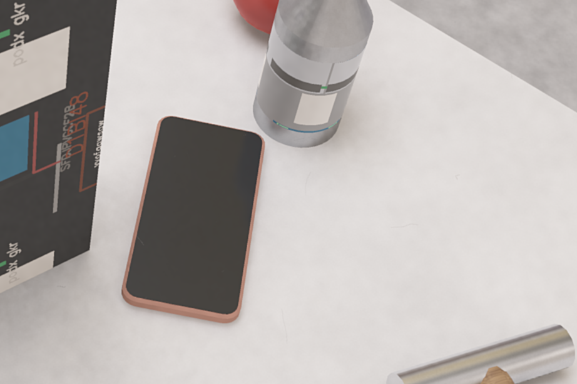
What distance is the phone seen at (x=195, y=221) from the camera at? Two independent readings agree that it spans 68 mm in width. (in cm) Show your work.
Physical size ≈ 6.8 cm (given)
Edge pixels: (138, 208), (252, 230)
Apparent size = √((252 − 138)² + (230 − 208)²) = 116 px
Focal length ≈ 1270 px
Distance = focal length × physical size ÷ apparent size = 1270 × 6.8 ÷ 116 = 74.4 cm
